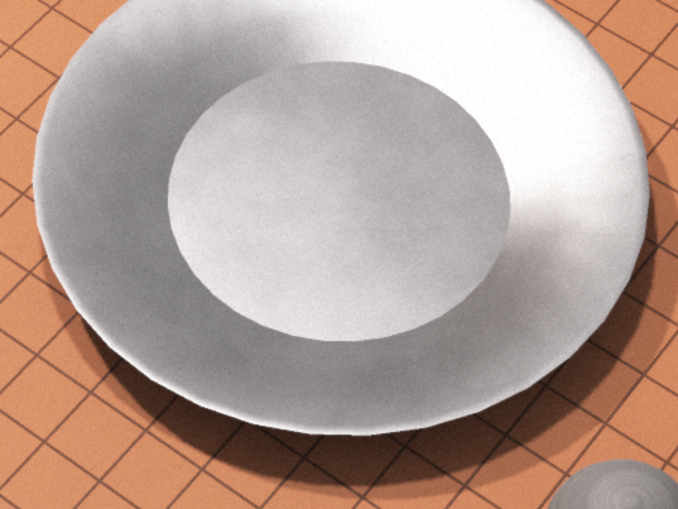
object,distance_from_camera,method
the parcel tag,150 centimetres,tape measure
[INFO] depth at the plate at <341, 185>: 69.8 centimetres
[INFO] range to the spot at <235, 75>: 71.9 centimetres
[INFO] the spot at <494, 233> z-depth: 69 centimetres
